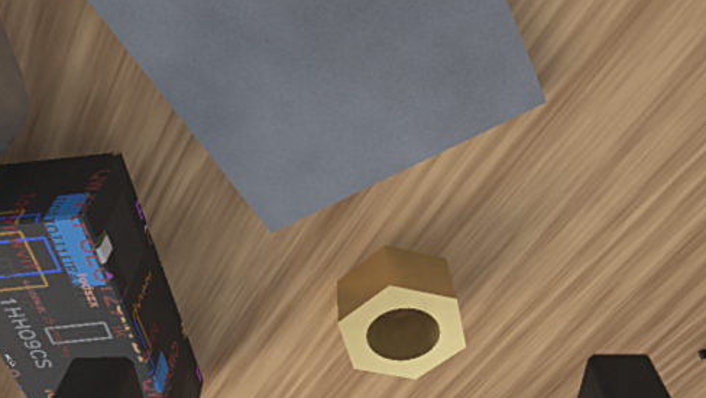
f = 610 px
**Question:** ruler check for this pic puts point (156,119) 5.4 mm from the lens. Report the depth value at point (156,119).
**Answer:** That 5.4 mm doesn't fit this picture. I'd estimate 176 mm.

